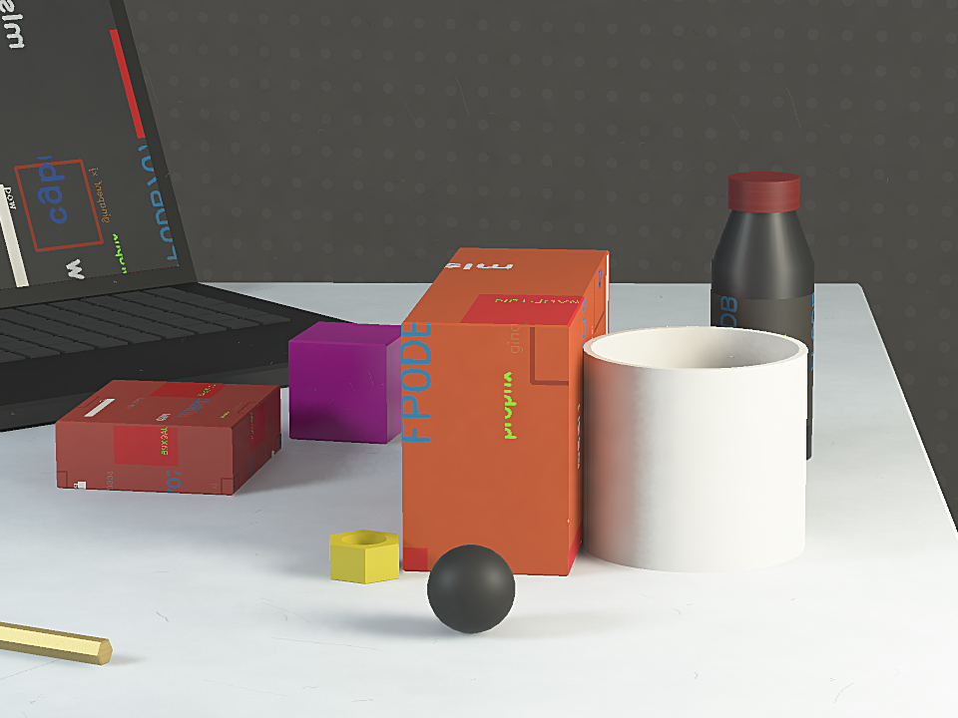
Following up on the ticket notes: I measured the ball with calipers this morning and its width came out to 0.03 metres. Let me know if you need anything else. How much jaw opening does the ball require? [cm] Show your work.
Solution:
True size = 3.0 cm (given)
No estimate is needed, so the answer is 3.0 cm.
